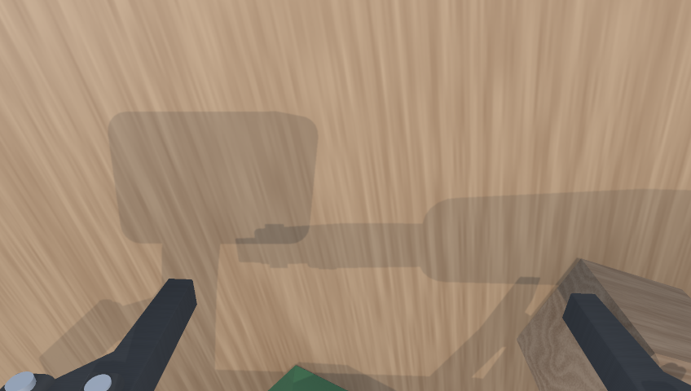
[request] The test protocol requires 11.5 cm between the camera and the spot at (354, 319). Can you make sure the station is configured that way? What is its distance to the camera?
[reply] 14.5 cm
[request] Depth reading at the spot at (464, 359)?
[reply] 15.5 cm
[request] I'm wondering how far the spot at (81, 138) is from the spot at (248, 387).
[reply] 11.2 cm
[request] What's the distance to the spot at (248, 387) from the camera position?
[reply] 16.4 cm
